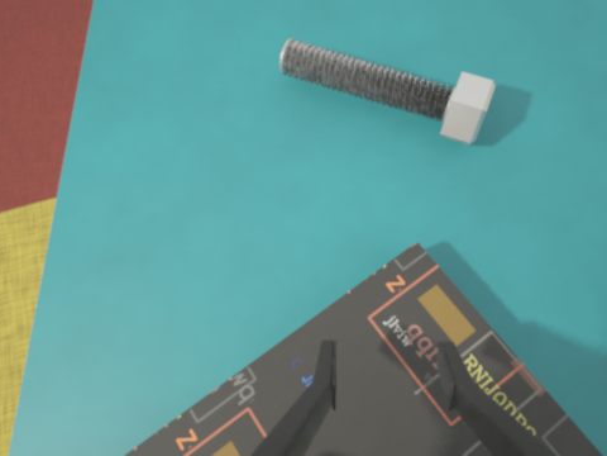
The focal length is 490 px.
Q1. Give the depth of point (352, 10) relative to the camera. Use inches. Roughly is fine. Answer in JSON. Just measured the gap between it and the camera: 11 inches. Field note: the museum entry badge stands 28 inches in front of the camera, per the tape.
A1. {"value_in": 11}

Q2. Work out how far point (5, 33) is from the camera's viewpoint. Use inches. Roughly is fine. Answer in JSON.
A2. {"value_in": 49}

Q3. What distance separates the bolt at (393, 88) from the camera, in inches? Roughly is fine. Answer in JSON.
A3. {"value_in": 9}

